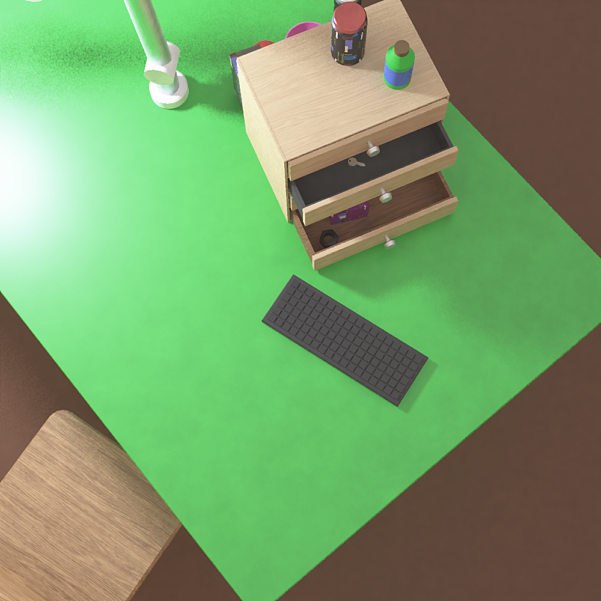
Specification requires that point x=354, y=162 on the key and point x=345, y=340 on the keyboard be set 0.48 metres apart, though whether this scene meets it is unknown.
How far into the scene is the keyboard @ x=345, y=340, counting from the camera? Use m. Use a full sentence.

The range from the camera to the keyboard @ x=345, y=340 is 2.4 metres.

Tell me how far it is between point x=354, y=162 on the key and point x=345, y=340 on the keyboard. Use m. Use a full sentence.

Taking depth into account, point x=354, y=162 on the key and point x=345, y=340 on the keyboard are 0.39 metres apart.

